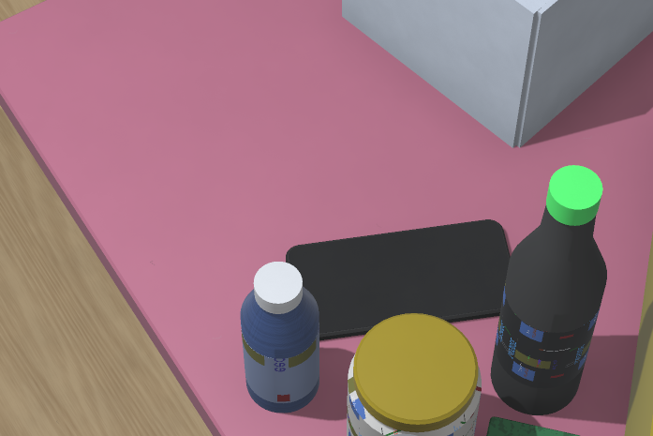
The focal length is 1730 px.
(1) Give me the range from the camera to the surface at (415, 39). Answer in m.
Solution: 1.28
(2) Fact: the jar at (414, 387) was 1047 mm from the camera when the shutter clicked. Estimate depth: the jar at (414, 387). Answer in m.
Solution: 1.047
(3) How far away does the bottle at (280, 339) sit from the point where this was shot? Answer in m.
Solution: 1.079
